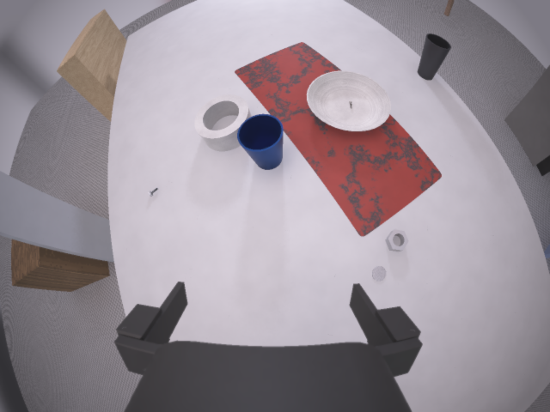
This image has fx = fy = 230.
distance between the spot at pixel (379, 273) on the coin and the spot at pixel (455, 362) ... 24.8cm
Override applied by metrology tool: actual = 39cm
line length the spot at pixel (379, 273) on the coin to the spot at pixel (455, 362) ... 39cm
